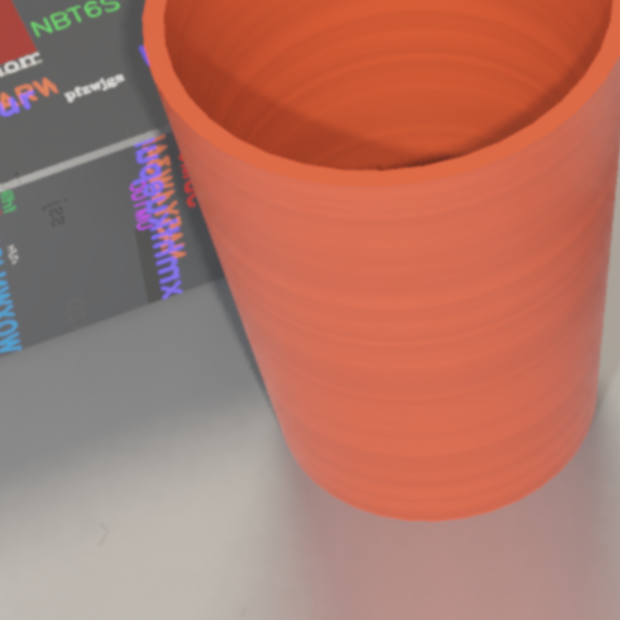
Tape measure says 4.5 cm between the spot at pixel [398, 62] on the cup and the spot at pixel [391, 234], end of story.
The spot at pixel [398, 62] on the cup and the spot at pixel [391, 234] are 4.5 cm apart.
